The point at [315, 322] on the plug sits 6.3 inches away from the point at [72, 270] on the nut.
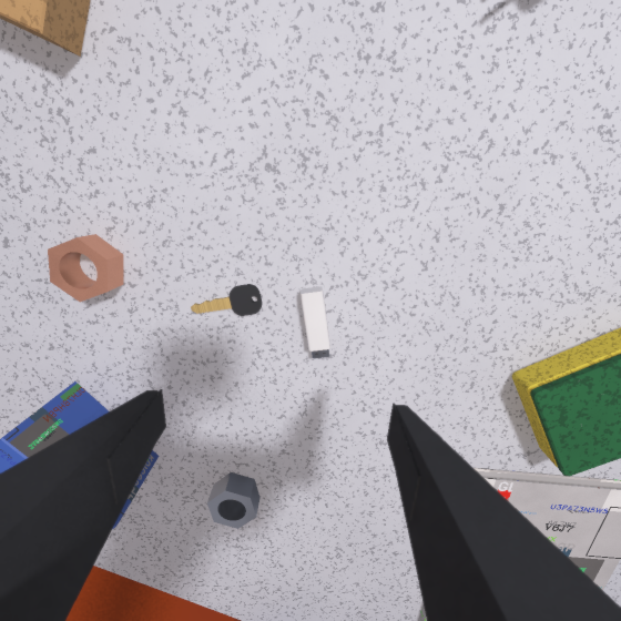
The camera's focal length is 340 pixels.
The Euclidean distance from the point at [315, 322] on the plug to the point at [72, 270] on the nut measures 6.3 inches.
